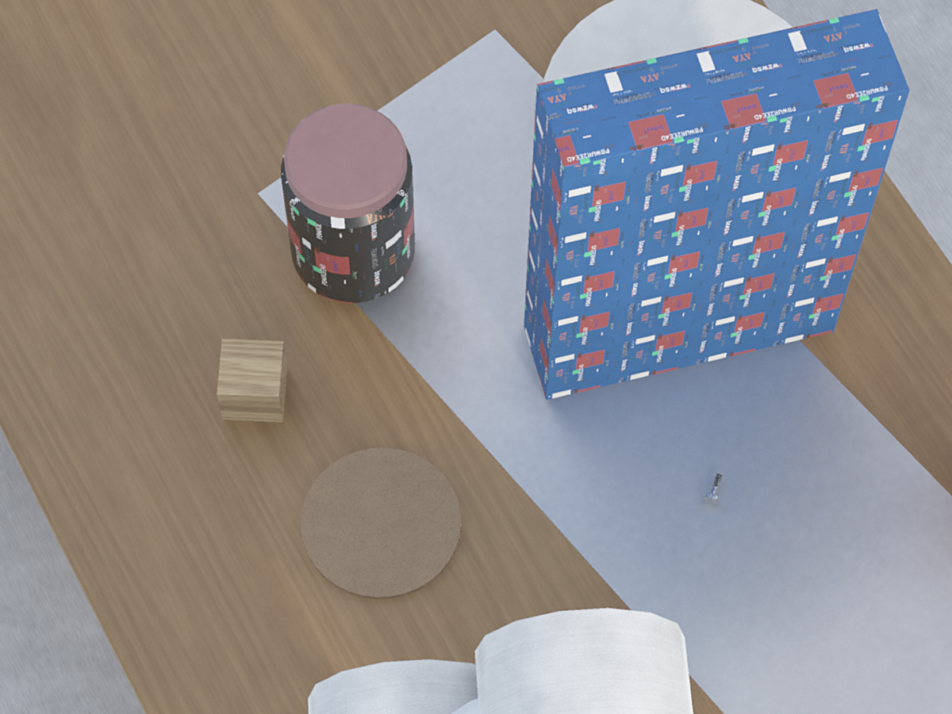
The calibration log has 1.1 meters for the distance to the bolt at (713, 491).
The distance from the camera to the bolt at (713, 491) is 1.1 meters.
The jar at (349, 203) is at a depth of 1.1 meters.
